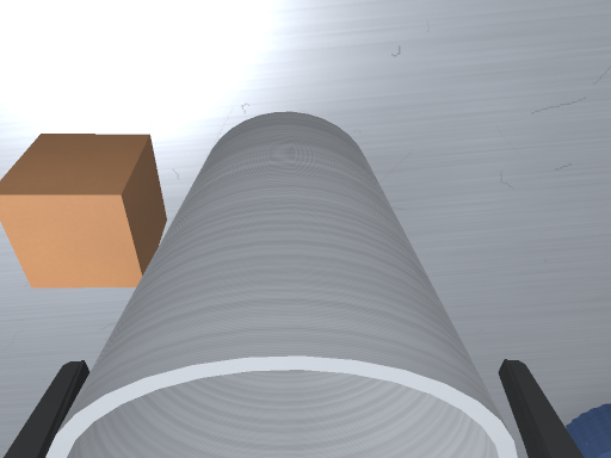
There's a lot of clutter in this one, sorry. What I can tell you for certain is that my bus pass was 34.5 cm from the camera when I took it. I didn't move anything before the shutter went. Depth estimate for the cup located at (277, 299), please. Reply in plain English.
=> About 7.3 cm.
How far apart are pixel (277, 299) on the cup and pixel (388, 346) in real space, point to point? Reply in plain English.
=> My estimate is 1.8 cm.
